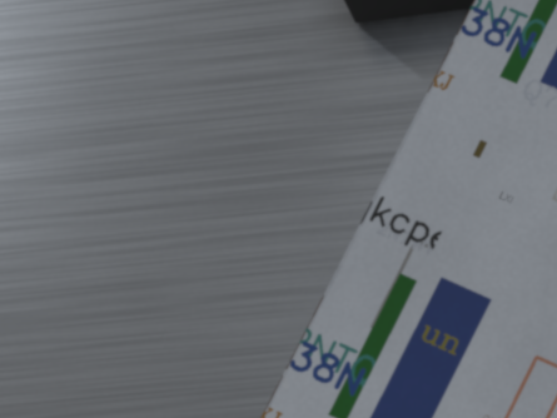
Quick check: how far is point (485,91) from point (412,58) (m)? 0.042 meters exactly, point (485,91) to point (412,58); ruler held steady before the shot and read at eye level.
0.042 meters
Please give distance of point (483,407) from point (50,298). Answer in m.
0.099 meters
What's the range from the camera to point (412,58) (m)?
0.707 meters
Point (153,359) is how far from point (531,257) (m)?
0.083 meters
